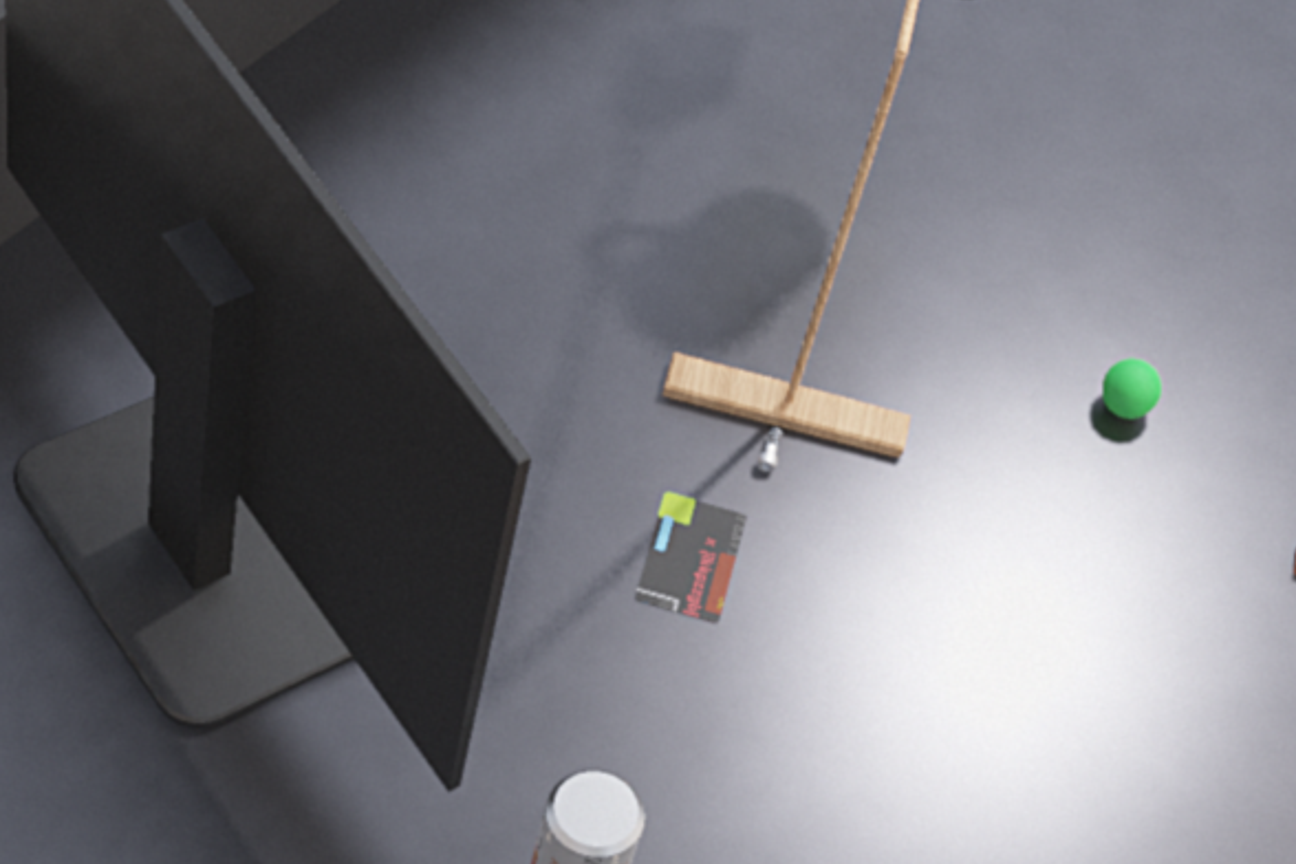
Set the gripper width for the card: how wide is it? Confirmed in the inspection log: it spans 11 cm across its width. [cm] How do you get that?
Actual size = 11.0 cm, as given
There's nothing to calculate: the width is 11.0 cm.
